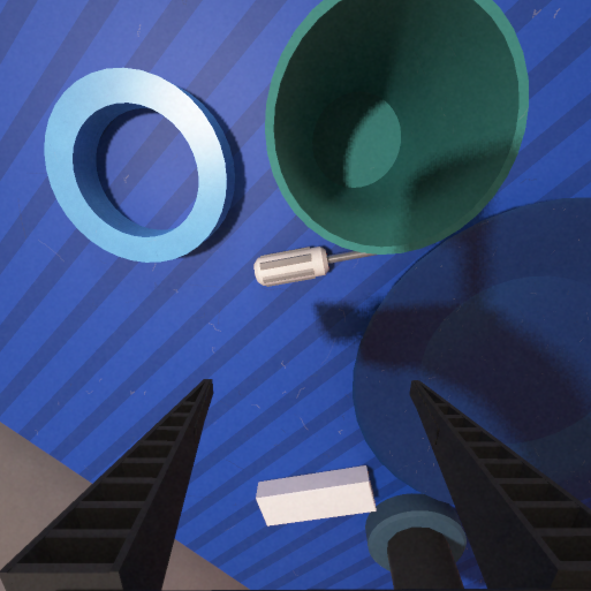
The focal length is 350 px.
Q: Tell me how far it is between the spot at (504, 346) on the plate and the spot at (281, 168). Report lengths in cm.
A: ~22.6 centimeters
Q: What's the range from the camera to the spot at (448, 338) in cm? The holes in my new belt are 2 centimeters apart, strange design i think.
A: Its depth is about 26 centimeters.
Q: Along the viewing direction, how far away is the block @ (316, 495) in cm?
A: Its depth is about 30.7 centimeters.
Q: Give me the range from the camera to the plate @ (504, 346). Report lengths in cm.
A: Approximately 26 centimeters.
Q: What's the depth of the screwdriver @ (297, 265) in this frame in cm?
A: The screwdriver @ (297, 265) sits about 22.7 centimeters away.
